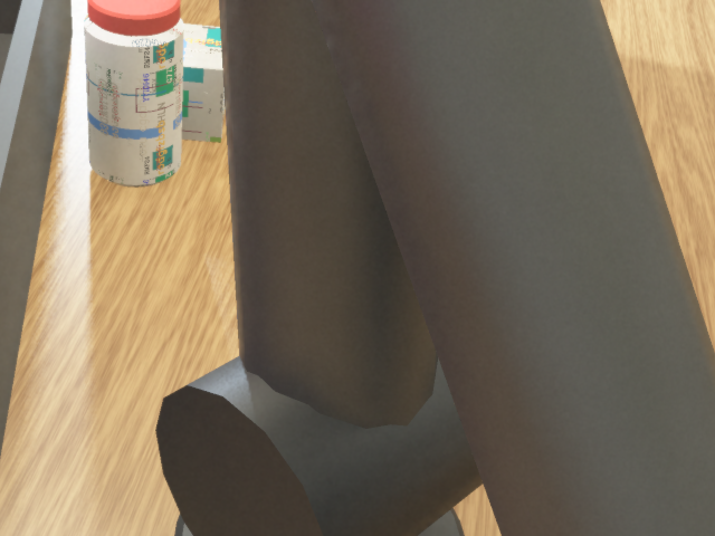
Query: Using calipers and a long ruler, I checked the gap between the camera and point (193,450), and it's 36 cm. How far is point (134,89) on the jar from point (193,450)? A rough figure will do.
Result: Straight line: 28 cm.
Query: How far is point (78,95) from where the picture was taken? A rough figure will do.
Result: It's 70 cm away.
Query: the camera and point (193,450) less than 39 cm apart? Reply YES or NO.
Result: YES.
